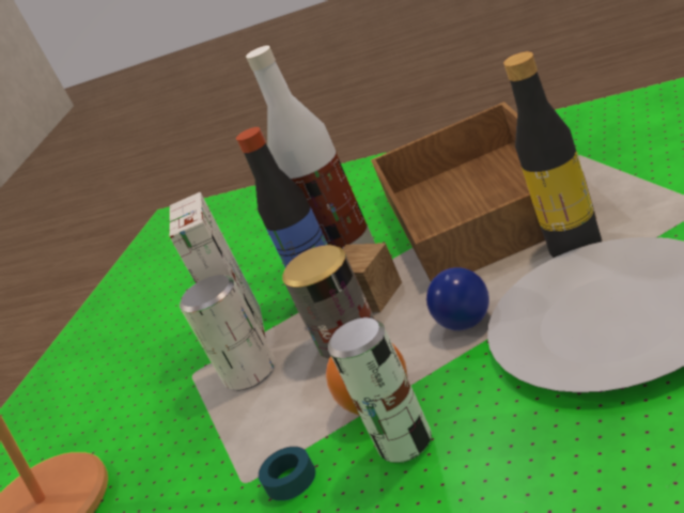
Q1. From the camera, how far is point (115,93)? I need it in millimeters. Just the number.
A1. 5618

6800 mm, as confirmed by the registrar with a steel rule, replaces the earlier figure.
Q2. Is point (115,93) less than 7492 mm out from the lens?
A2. Yes.

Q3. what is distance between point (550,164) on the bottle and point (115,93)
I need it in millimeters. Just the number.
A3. 6116

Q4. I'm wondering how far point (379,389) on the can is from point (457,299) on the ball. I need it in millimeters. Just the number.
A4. 217

